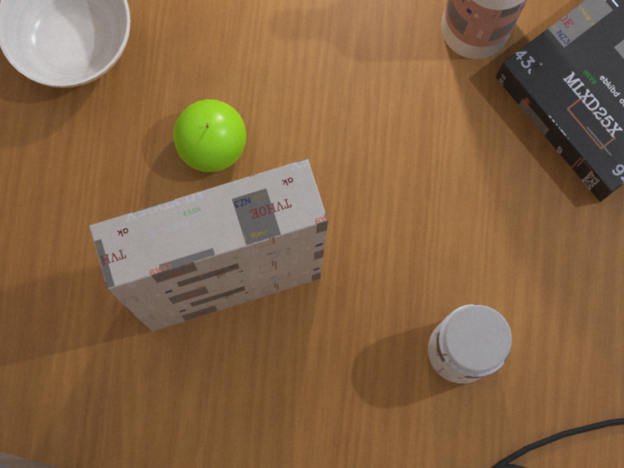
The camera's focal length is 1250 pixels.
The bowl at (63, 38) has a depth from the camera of 136 cm.
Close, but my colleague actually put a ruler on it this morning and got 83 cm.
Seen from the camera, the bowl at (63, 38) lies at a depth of 83 cm.
